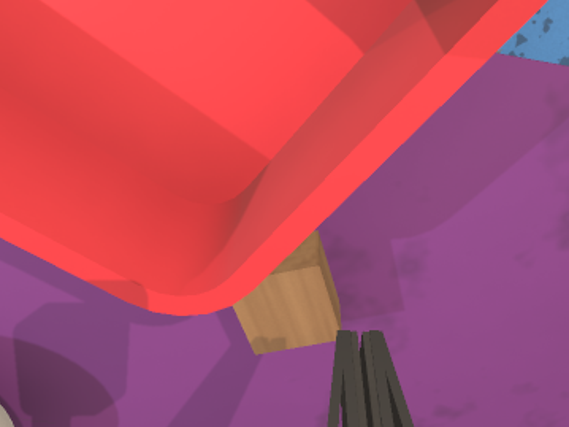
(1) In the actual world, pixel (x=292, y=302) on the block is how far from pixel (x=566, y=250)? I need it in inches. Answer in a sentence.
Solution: The straight-line distance between pixel (x=292, y=302) on the block and pixel (x=566, y=250) is 4 inches.
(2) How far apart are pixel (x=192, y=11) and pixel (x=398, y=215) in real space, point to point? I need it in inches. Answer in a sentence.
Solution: Measured in 3D, the distance from pixel (x=192, y=11) to pixel (x=398, y=215) is 3.6 inches.
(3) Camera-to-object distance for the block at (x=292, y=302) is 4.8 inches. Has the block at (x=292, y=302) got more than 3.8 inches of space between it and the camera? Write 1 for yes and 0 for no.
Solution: 1
